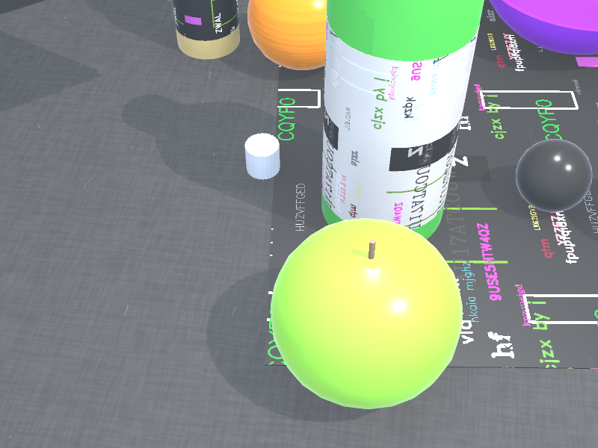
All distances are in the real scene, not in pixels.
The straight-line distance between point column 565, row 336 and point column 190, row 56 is 11.9 inches.
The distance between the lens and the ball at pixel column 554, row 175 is 16.5 inches.
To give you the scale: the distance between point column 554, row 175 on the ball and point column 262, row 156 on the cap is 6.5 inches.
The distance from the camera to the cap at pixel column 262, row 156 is 18.6 inches.
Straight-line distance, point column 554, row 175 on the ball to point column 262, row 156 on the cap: 6.5 inches.
